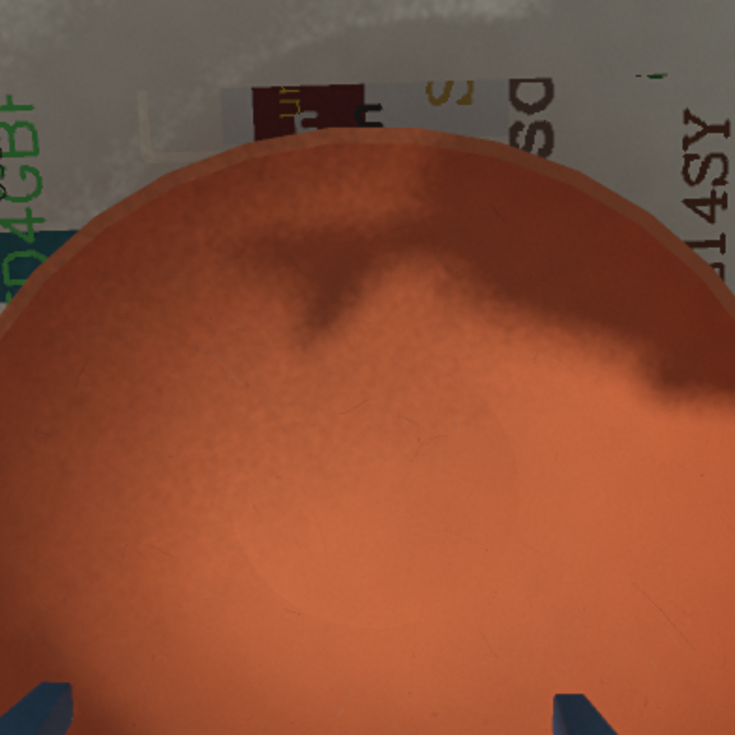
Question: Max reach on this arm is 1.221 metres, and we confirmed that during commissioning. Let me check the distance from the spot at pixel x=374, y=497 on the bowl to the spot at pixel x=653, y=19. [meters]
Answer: 0.141

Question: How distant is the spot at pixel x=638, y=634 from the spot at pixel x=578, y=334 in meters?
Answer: 0.079

